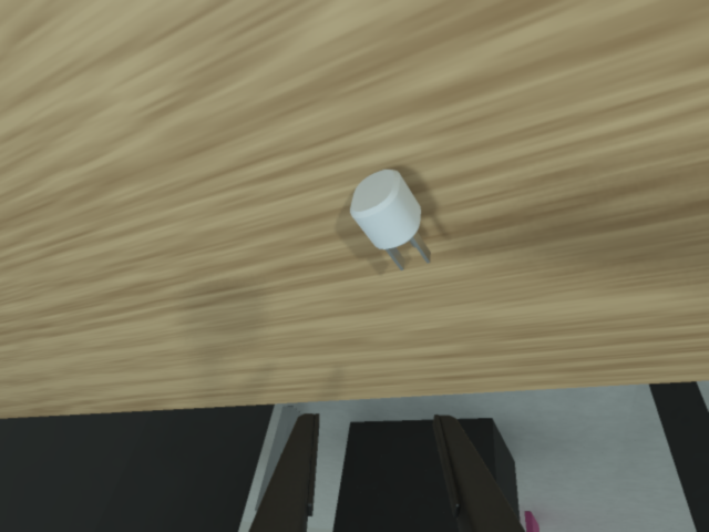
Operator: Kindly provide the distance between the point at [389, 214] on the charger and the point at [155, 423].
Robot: roughly 108.8cm
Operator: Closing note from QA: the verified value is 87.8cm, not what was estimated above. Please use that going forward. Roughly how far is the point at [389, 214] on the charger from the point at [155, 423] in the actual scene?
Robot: 87.8cm
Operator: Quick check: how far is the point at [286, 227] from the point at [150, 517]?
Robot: roughly 86.5cm
